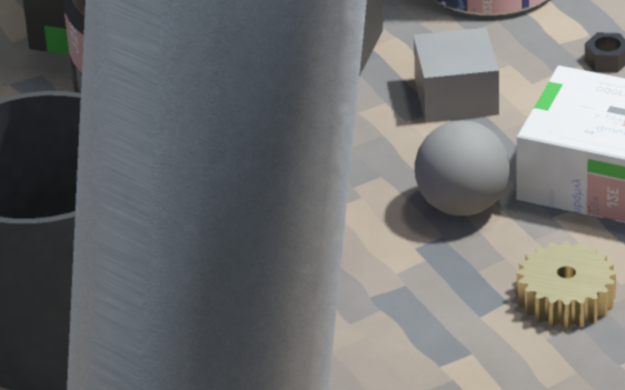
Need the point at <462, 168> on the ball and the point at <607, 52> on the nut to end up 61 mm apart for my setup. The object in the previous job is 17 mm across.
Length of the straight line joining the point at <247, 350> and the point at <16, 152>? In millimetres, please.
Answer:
around 440 mm
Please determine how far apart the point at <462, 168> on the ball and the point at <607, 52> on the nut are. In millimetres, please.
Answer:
around 143 mm
